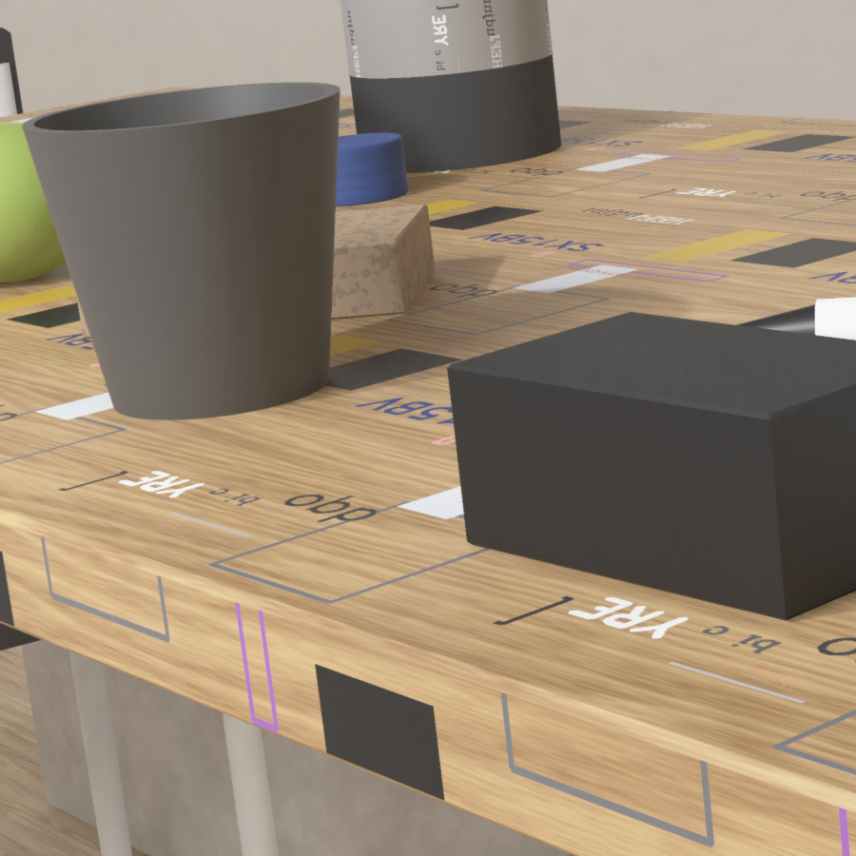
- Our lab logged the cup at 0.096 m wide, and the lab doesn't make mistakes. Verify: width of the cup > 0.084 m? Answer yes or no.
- yes
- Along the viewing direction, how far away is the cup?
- 0.861 m
